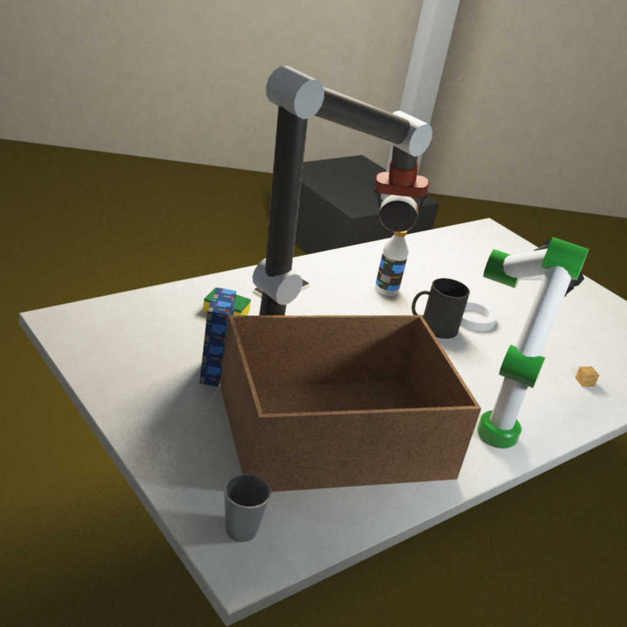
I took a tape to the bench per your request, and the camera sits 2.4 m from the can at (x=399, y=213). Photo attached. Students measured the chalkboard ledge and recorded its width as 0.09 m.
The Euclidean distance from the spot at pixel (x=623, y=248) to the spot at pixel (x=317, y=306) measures 3.8 m.
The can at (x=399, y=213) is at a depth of 2.4 m.
